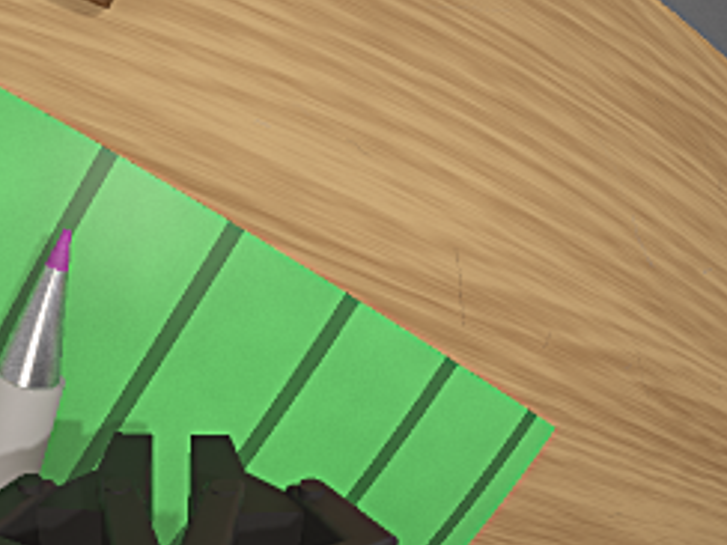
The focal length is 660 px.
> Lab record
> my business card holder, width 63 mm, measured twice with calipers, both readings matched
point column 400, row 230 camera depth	161 mm
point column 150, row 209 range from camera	141 mm
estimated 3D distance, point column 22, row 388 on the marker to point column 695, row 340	199 mm
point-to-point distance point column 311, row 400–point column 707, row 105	149 mm
